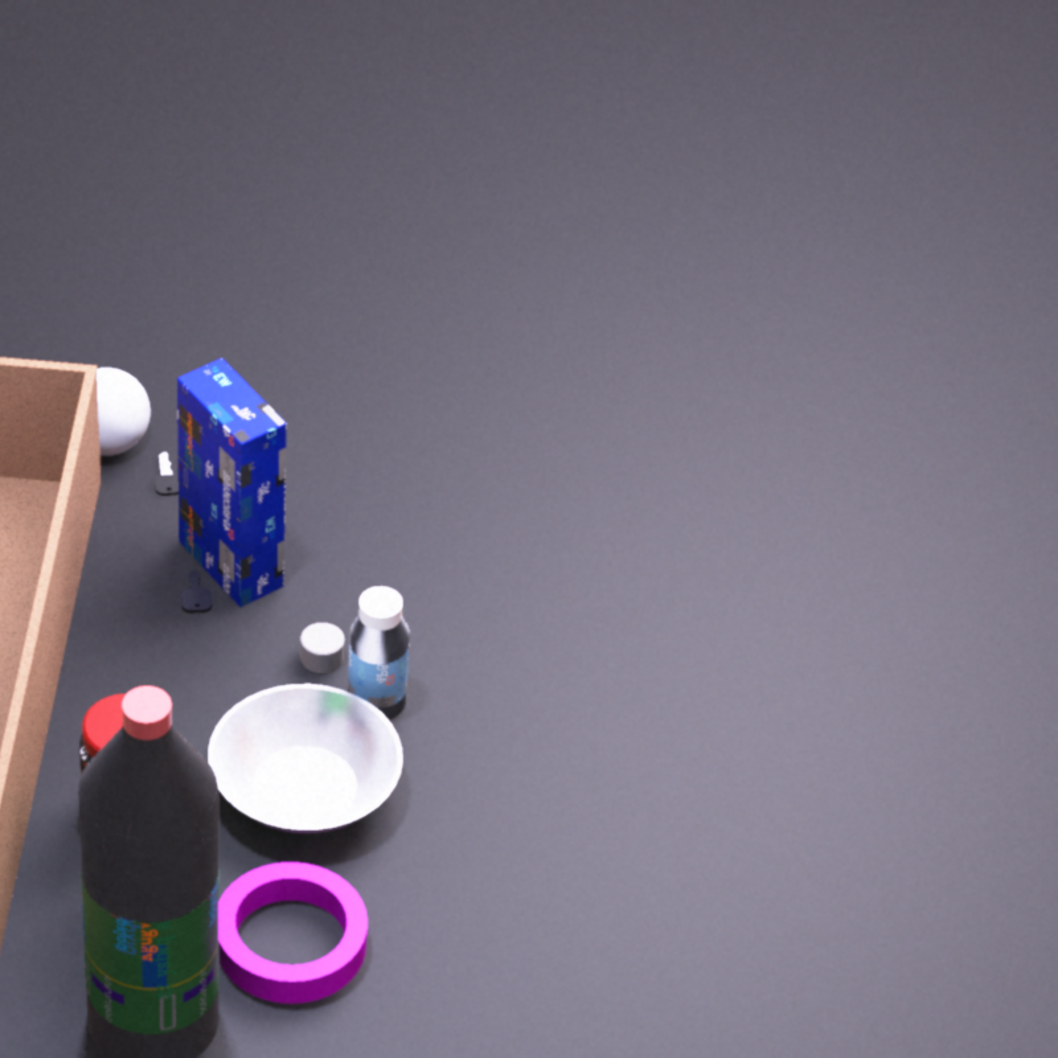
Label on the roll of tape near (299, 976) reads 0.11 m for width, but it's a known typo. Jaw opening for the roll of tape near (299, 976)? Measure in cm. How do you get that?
Depth ≈ 260.1 cm
Edge pixels: (220, 933), (365, 933)
Apparent span = 365 − 220 = 145 px
Focal length ≈ 3860 px
Real span = depth × apparent span ÷ focal length = 260.1 × 145 ÷ 3860 = 9.8 cm
